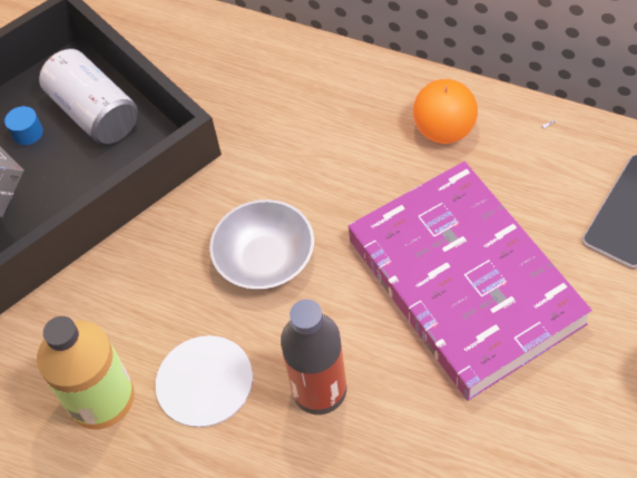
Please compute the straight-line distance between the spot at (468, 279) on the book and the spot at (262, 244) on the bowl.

About 24.4 cm.

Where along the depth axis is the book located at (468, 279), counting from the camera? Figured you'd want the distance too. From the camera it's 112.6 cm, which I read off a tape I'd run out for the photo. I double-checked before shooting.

112.6 cm.

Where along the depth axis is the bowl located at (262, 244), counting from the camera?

About 120.5 cm.

